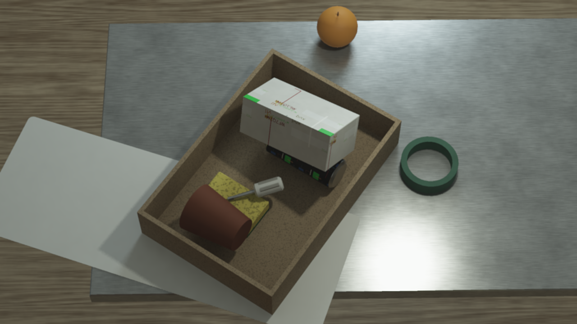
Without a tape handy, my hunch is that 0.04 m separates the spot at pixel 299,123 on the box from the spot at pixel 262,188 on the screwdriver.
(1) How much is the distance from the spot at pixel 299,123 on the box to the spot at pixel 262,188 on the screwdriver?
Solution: 0.13 m
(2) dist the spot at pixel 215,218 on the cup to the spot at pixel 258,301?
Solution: 0.15 m
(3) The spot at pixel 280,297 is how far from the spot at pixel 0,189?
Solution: 0.51 m
